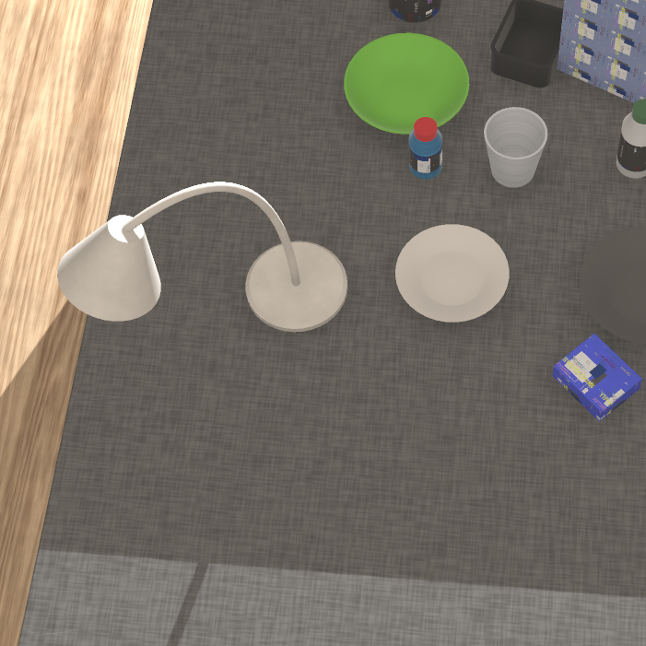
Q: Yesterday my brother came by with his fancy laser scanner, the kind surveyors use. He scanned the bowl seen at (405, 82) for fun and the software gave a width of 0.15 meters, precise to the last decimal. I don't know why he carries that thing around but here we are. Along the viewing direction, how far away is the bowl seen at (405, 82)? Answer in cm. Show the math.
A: Actual size: about 15.0 cm, as given
Opposite edges: (347, 97), (466, 68)
Apparent size = sqrt((466 - 347)^2 + (97 - 68)^2) = 122 px
Focal length: about 1730 px
Depth = focal length * actual size / apparent size = 1730 * 15.0 / 122 = 212.7 cm
